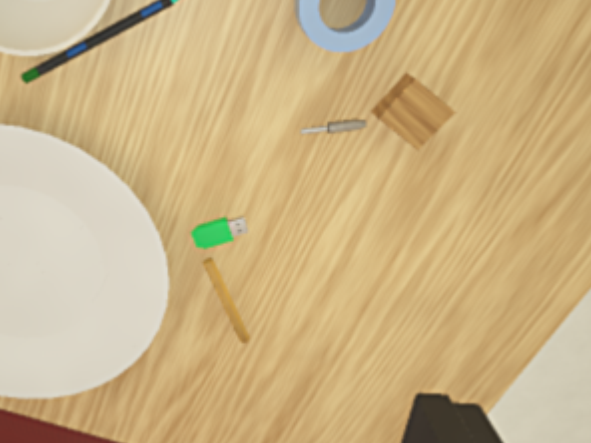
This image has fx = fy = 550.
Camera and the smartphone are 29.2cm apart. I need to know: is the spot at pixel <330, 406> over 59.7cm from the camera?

no

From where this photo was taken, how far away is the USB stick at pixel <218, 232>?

39.2cm

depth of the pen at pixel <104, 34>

32.1cm

